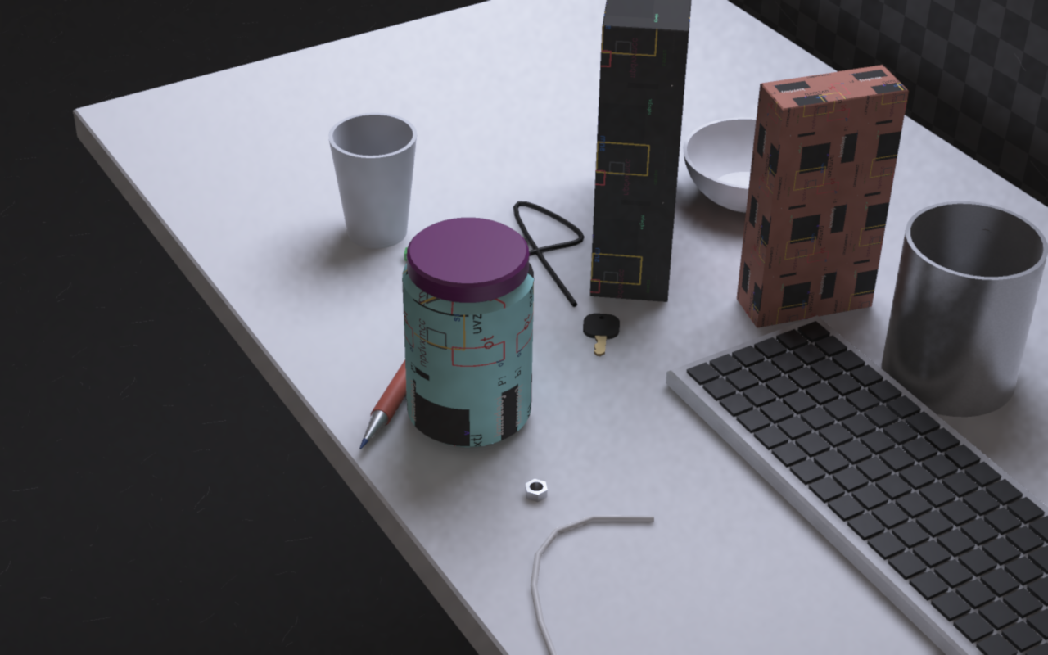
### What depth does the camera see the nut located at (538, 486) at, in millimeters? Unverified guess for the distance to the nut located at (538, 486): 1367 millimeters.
1075 millimeters

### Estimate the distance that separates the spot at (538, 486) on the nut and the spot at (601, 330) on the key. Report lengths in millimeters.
170 millimeters

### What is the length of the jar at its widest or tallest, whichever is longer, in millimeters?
148 millimeters

